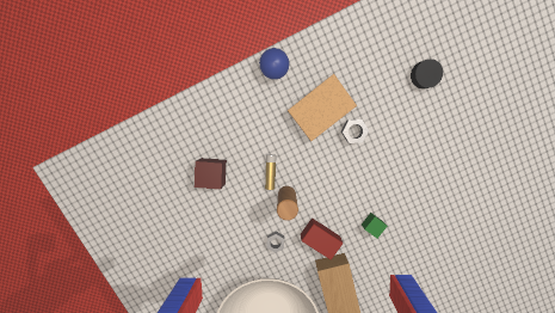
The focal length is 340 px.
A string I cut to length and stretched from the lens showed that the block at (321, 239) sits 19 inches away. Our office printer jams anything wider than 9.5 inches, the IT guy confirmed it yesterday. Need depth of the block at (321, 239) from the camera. 19 inches, going by the figure you gave.
